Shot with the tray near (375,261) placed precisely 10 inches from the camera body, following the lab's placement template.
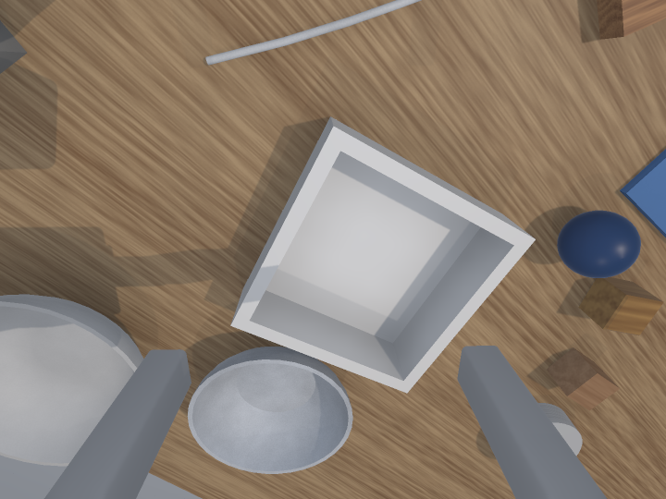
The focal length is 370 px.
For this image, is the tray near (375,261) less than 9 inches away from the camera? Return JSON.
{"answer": false}
